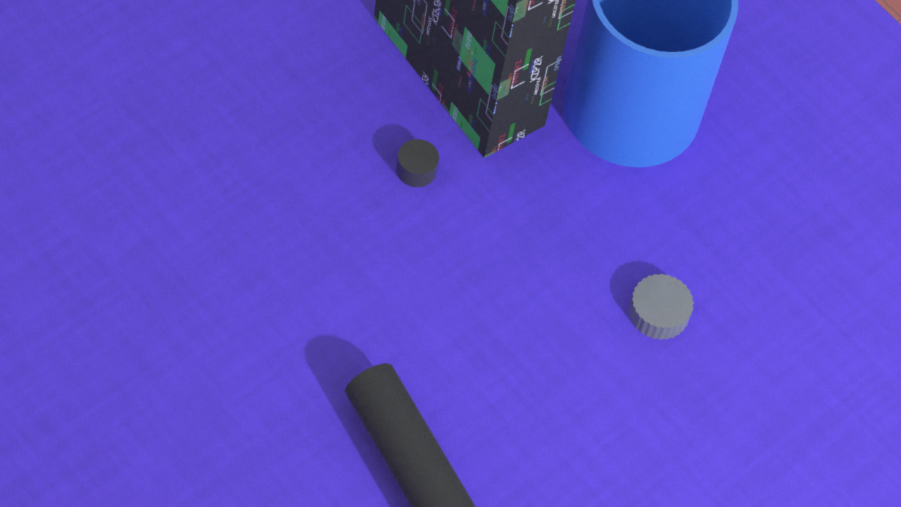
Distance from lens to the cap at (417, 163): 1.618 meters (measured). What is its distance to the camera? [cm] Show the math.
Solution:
Distance from the camera ≈ 161.8 cm (given)
So the depth is 161.8 cm.
